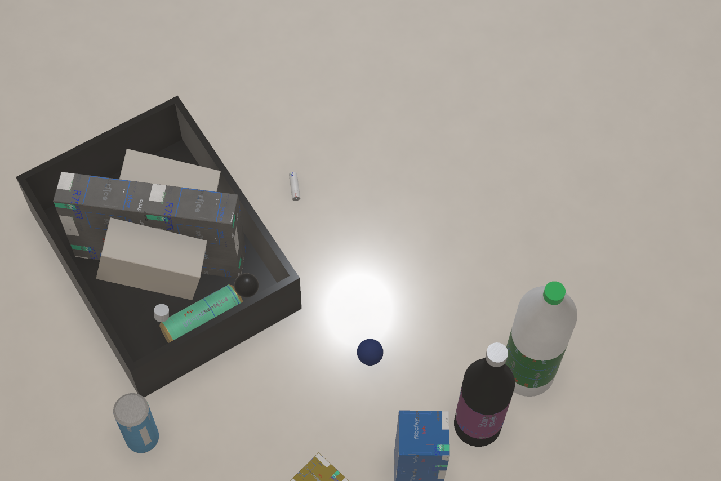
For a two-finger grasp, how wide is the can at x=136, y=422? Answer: 5cm
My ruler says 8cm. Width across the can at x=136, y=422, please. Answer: 8cm
